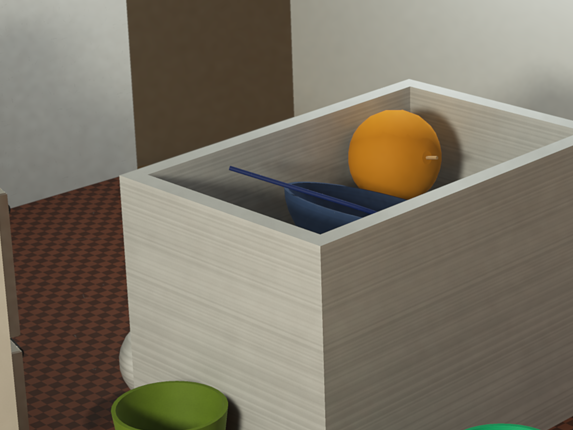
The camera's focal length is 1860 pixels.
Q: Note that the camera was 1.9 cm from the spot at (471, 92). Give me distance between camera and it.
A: I think there's been a mix-up: it looks like 1.88 m, not 1.9 cm.
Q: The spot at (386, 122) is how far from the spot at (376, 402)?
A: 0.25 m
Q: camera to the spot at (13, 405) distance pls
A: 1.28 m
